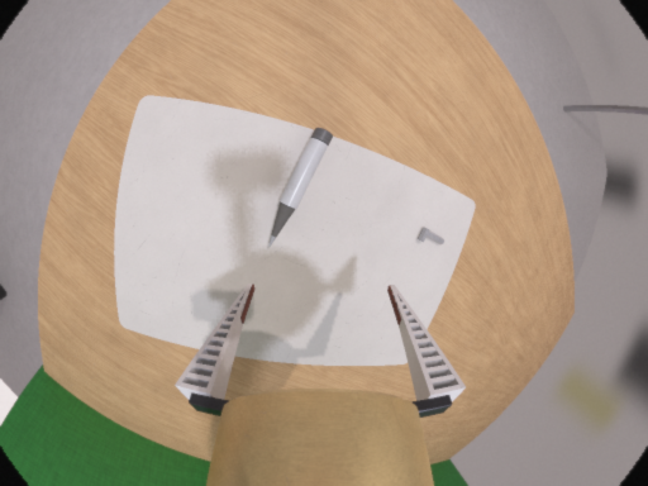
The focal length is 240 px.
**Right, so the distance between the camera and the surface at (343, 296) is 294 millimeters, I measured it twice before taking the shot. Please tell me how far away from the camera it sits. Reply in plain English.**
The depth is 294 millimeters.

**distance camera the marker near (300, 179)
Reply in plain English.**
Depth: 222 millimeters.

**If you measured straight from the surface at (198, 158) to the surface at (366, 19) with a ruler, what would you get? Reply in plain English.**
It comes to 266 millimeters.

